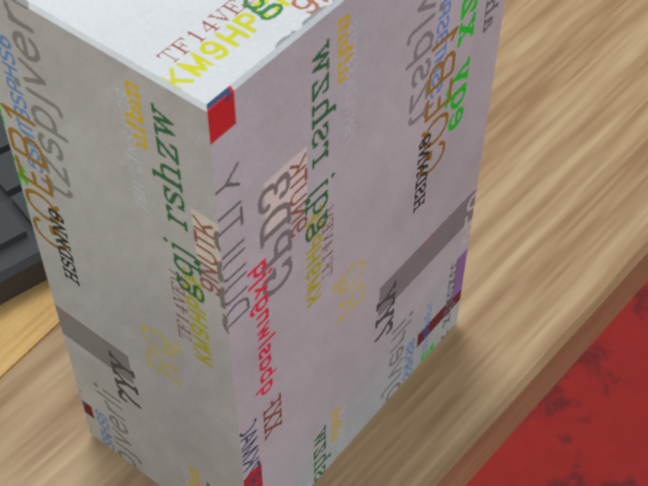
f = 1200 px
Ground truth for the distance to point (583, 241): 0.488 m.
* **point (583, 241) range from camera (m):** 0.488
